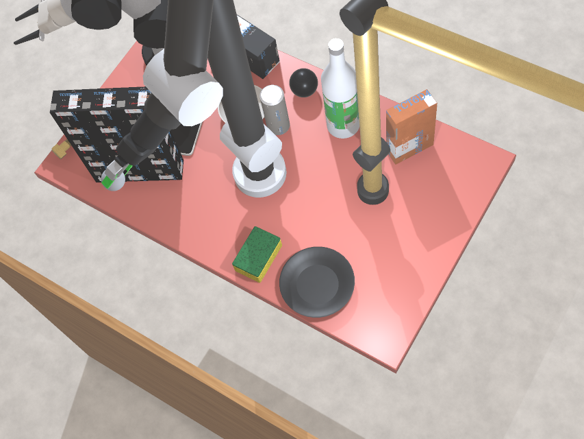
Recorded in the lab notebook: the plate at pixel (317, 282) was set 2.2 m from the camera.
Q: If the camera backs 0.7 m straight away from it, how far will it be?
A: 2.9 m
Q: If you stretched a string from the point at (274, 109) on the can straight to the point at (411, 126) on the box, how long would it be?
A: 0.36 m
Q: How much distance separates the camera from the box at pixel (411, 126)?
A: 2.18 m
